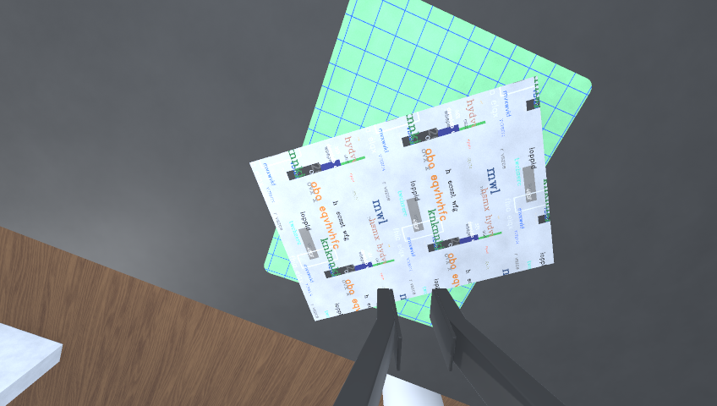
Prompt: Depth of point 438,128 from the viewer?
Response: around 27.9 cm

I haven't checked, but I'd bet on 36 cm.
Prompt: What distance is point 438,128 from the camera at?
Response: around 27.9 cm

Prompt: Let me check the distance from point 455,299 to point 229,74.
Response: around 35.1 cm

